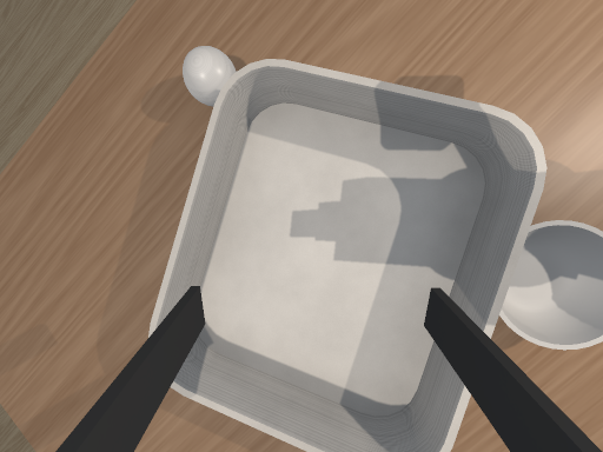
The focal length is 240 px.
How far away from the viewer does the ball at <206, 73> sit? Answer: 0.167 m.
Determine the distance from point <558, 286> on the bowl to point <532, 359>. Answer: 0.055 m.
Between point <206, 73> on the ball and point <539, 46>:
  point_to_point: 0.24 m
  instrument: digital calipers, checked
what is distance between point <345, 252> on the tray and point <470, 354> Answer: 0.119 m.
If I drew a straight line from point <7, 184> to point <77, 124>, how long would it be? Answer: 0.097 m.
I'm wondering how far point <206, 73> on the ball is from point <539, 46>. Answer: 0.24 m.
